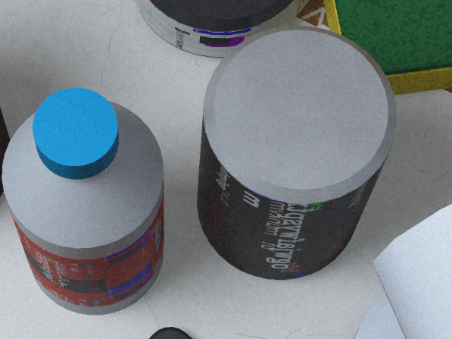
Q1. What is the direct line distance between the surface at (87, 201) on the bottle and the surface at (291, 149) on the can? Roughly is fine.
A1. 0.08 m

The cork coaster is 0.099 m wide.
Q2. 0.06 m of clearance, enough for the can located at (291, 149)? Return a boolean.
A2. false

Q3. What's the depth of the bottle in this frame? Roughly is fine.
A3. 0.46 m

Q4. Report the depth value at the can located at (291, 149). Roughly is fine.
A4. 0.47 m

